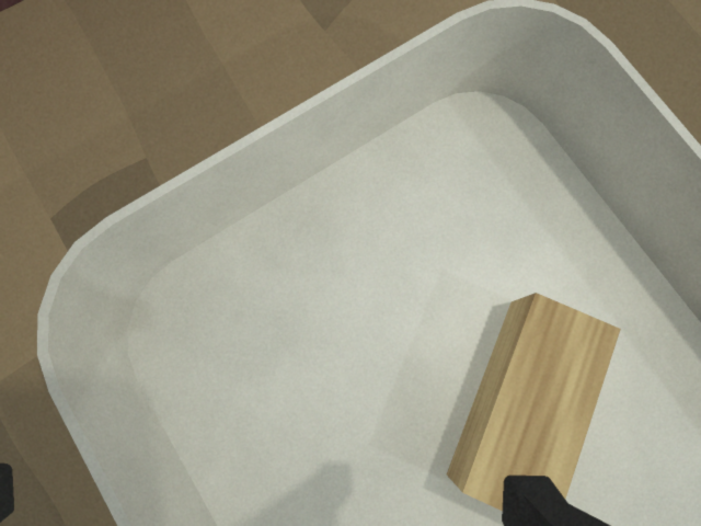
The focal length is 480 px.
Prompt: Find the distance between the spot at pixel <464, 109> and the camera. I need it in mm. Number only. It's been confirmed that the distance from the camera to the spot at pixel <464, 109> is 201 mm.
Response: 201

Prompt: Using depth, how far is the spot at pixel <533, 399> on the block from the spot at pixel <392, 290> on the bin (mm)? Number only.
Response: 62

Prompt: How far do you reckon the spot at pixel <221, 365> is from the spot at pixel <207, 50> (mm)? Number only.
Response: 133

